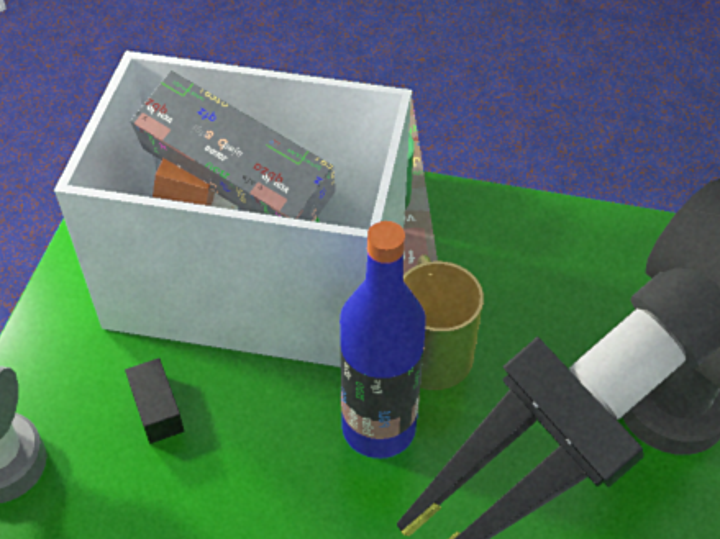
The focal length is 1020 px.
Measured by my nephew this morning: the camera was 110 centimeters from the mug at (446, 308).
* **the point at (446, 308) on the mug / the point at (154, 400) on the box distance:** 32 centimeters
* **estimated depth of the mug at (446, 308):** 110 centimeters
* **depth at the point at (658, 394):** 101 centimeters
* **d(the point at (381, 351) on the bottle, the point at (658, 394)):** 32 centimeters
